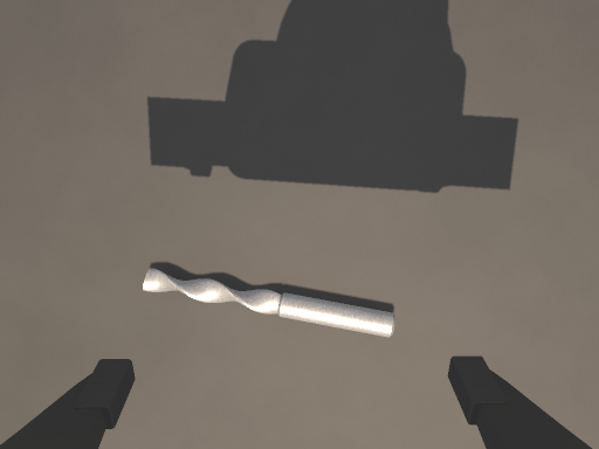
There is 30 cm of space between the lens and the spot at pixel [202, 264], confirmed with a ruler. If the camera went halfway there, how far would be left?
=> 15 cm.
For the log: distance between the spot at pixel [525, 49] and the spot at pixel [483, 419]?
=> 20.2 cm.
